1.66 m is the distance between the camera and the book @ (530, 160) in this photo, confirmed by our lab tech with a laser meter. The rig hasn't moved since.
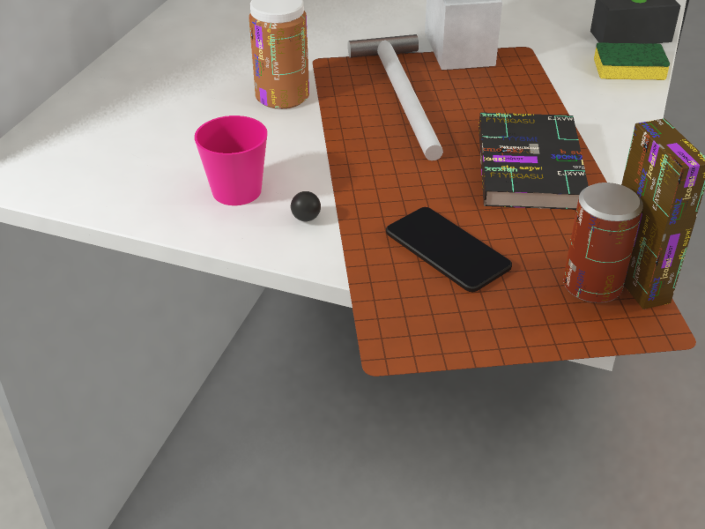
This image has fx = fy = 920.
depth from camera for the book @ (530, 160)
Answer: 1.66 m.
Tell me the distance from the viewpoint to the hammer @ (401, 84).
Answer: 1.874 m.
